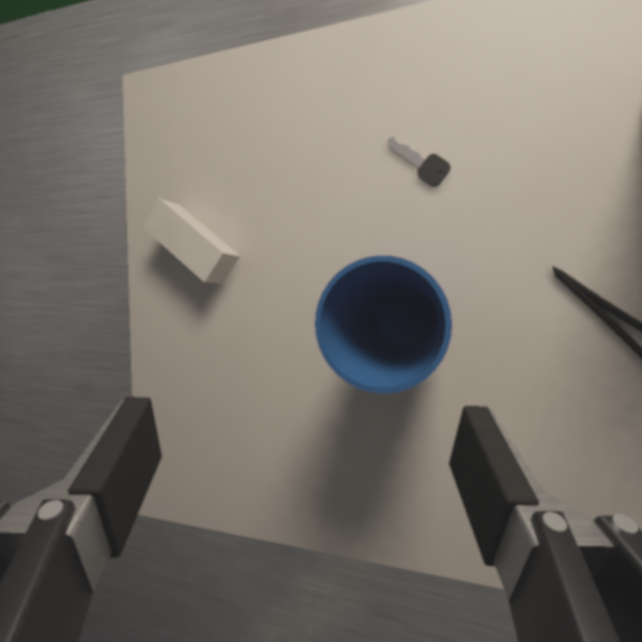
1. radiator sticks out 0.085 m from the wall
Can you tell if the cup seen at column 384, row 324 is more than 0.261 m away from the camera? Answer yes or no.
Yes.
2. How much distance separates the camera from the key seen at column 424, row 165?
0.3 m.
